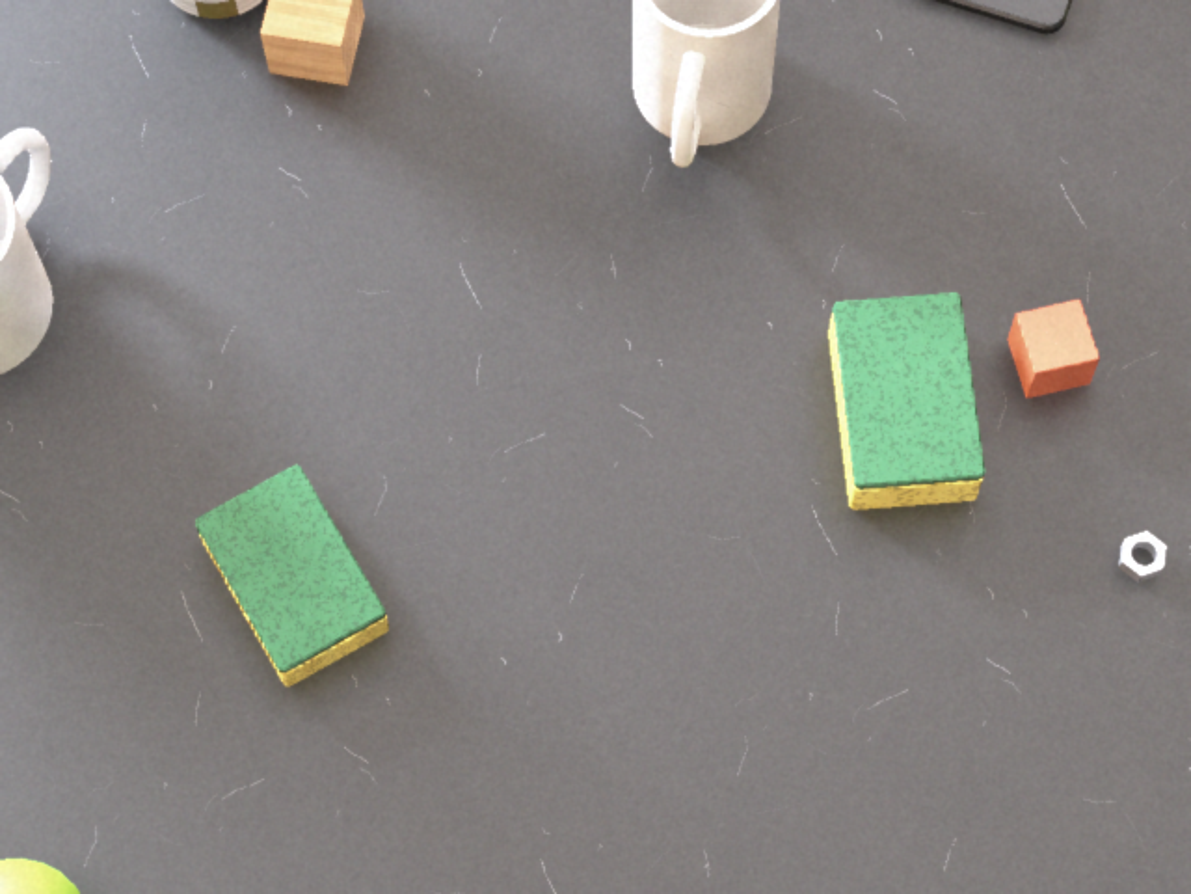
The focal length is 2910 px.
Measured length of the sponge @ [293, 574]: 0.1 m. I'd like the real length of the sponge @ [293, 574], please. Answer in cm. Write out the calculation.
Real size = 10.0 cm, as given
Answer: 10.0 cm
